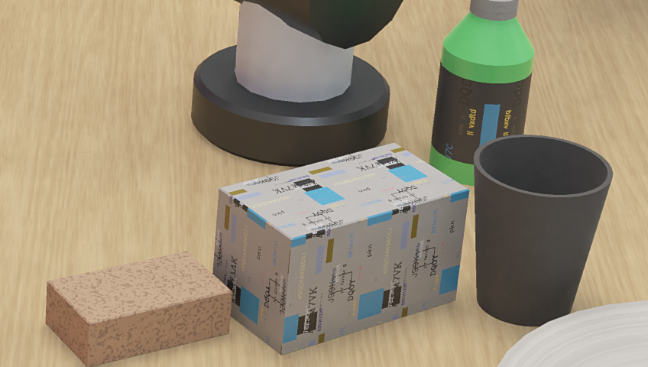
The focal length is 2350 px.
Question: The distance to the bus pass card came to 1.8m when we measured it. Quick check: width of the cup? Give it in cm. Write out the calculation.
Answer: Distance from the camera ≈ 133.1 cm
Edges: (475, 230), (595, 230)
Size in pixels = 595 - 475 = 120 px
Physical size = distance from the camera × size in pixels / focal length = 133.1 × 120 / 2350 = 6.8 cm
